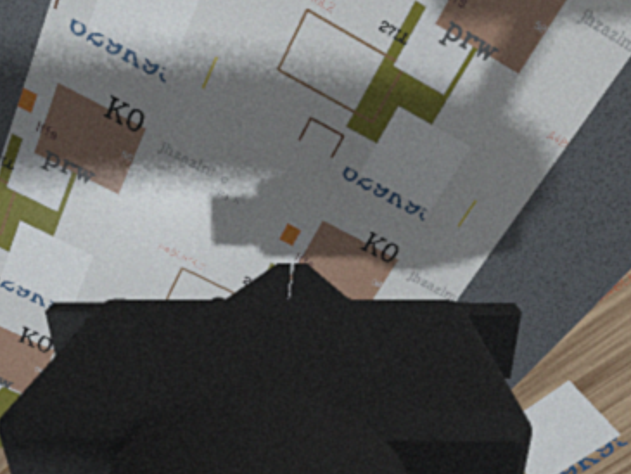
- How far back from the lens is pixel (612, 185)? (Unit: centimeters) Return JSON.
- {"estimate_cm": 18.9}
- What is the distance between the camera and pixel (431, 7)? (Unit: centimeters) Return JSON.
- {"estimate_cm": 16.7}
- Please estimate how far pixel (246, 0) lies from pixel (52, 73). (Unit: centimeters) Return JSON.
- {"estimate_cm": 8.5}
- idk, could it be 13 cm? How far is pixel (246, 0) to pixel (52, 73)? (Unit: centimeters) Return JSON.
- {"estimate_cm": 8.5}
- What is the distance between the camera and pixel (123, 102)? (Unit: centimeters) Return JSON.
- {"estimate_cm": 18.2}
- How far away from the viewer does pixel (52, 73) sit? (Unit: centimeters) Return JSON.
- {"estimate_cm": 17.8}
